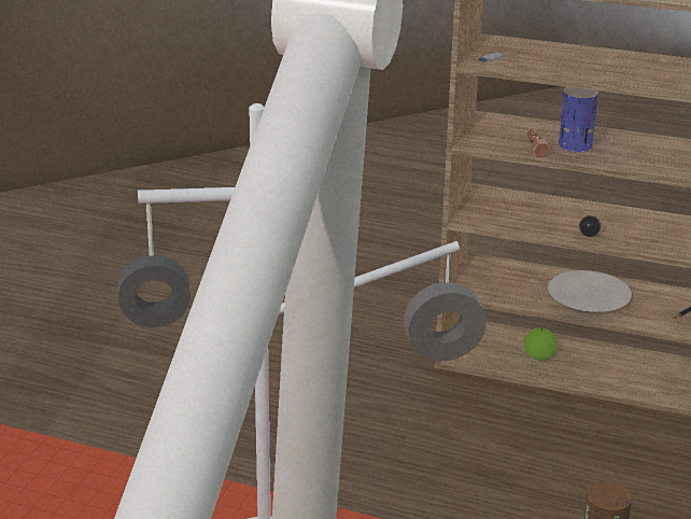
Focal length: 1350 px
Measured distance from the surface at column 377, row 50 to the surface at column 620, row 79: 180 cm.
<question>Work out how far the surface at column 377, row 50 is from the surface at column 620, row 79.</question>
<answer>I get 180 cm.</answer>
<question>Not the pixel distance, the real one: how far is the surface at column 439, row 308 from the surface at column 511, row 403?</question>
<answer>I get 164.9 cm.</answer>
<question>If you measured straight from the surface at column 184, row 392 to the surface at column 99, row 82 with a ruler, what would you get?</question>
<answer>300.7 cm</answer>
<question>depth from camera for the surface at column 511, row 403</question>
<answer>274.5 cm from the camera.</answer>
